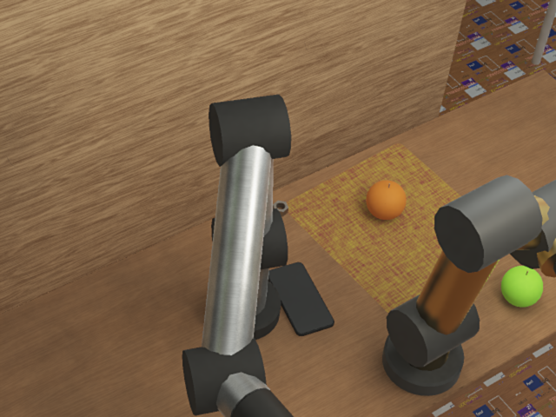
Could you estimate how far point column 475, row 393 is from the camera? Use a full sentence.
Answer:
The camera sees point column 475, row 393 at a depth of 9.1 feet.
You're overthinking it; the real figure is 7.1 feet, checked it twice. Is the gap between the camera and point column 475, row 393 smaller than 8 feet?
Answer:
yes
